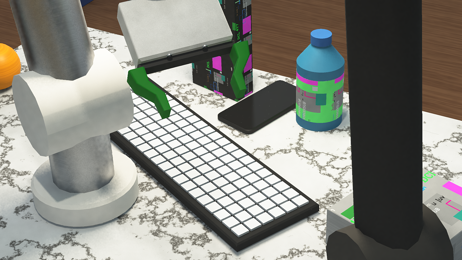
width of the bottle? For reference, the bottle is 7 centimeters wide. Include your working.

Real size = 7.0 cm (from the question)
No estimate is needed, so the answer is 7.0 cm.
